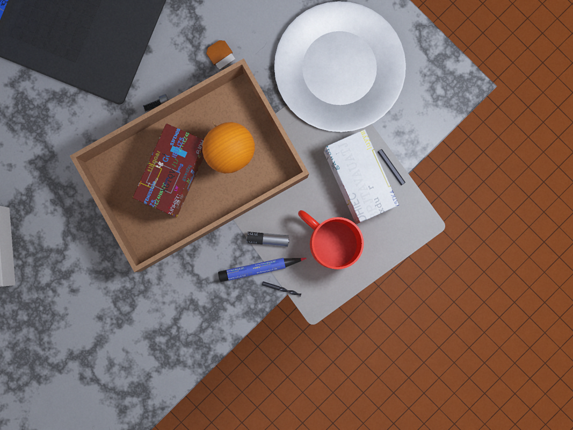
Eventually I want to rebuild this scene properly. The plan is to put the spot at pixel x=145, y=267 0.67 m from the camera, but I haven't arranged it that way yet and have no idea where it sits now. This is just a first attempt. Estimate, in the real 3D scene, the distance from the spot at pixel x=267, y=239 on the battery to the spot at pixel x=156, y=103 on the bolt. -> 0.28 m.
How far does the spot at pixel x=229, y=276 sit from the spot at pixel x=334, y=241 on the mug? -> 0.17 m.
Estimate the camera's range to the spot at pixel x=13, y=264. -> 1.52 m.
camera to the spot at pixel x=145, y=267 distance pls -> 1.5 m.
